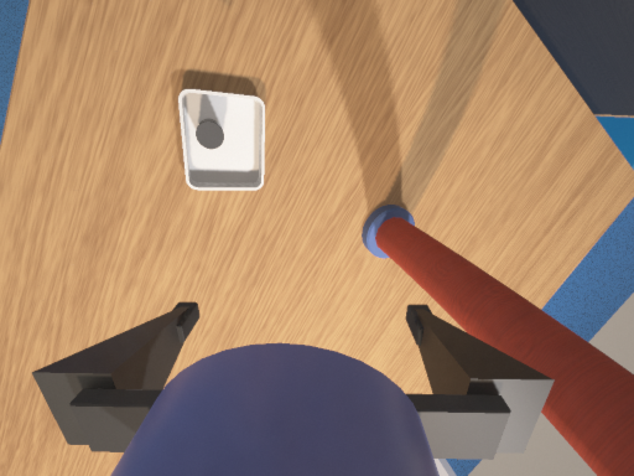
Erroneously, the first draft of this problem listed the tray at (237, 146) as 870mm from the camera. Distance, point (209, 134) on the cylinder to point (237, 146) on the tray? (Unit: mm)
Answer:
about 57mm
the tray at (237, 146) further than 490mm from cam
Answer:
no
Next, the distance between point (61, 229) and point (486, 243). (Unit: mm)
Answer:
about 685mm
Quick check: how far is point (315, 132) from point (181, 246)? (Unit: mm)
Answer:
about 233mm
